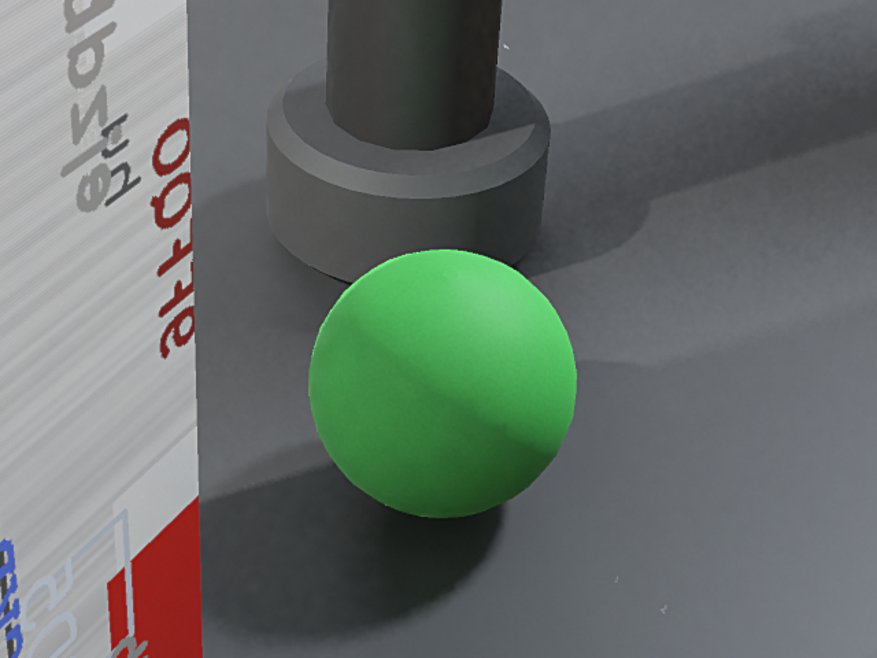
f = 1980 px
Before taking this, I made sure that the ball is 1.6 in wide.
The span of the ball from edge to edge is 1.6 in.
